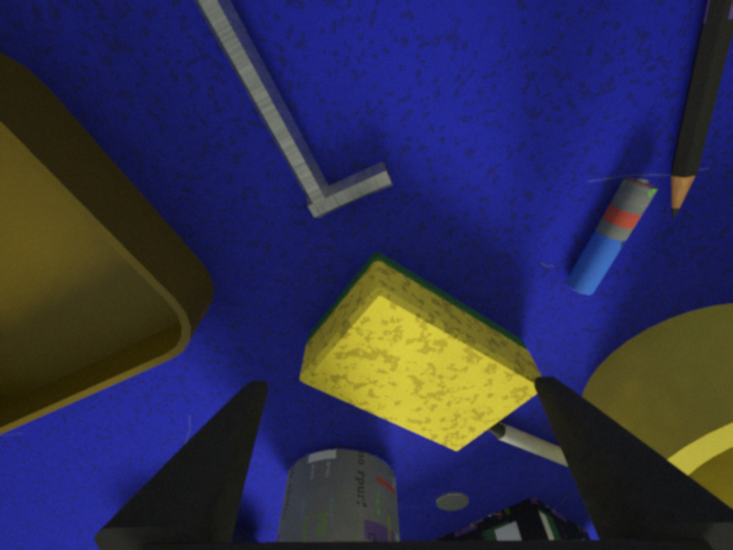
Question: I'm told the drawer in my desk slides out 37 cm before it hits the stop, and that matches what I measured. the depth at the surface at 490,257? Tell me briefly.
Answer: Depth: 14.8 cm.

